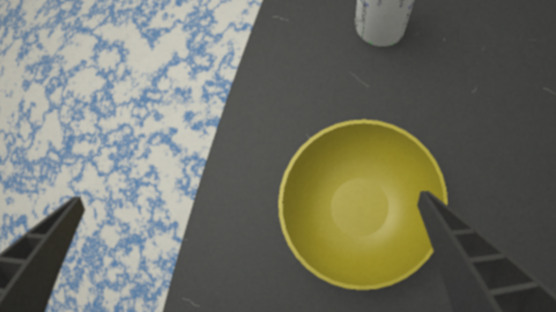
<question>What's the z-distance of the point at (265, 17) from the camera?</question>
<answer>Approx. 15.9 inches</answer>
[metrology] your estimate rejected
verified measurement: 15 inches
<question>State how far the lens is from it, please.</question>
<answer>15 inches</answer>
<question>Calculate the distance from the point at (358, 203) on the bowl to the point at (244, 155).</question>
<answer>Approx. 4.5 inches</answer>
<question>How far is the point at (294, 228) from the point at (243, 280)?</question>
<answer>Approx. 3 inches</answer>
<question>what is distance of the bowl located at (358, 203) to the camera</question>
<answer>Approx. 12.9 inches</answer>
